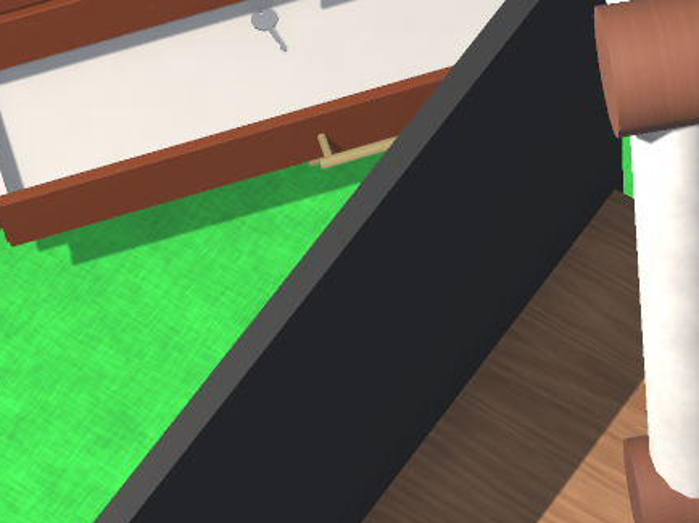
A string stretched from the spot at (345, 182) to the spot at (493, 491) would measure 123cm.
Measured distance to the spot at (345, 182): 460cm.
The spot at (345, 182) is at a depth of 460cm.
